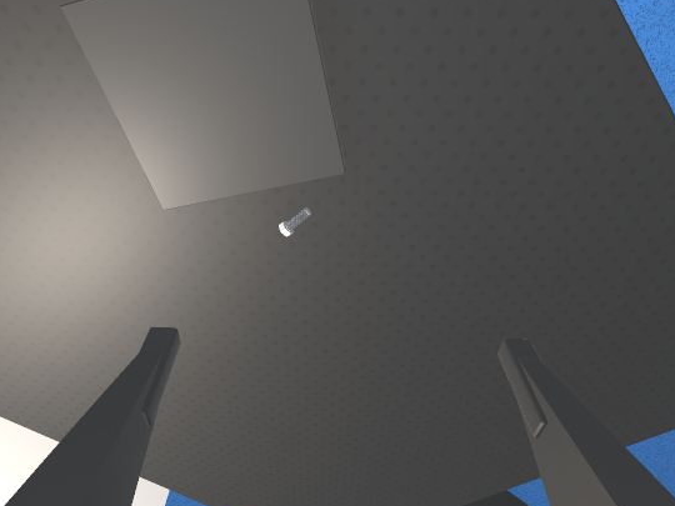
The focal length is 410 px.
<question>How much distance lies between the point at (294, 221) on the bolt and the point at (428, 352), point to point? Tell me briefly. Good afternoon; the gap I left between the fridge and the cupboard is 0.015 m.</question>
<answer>Approximately 0.228 m.</answer>
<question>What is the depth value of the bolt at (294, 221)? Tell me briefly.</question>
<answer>It's 0.359 m away.</answer>
